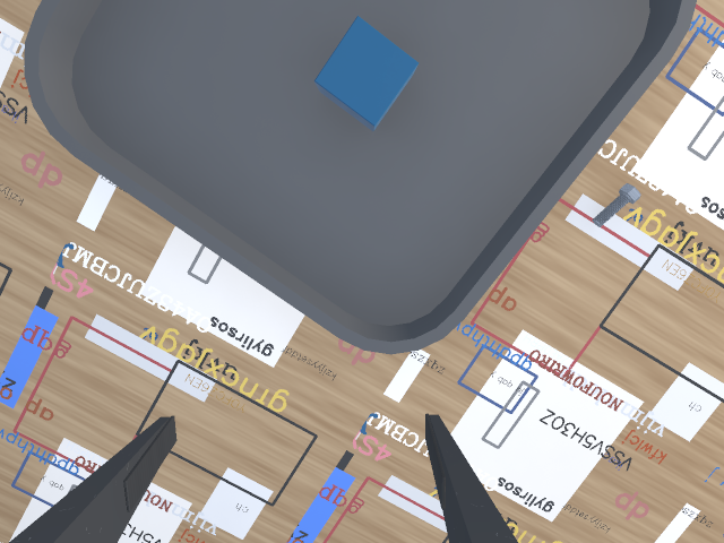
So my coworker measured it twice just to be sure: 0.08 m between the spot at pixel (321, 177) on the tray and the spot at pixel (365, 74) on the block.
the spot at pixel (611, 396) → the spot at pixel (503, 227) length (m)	0.16
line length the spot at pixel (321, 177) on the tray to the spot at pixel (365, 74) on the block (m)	0.08
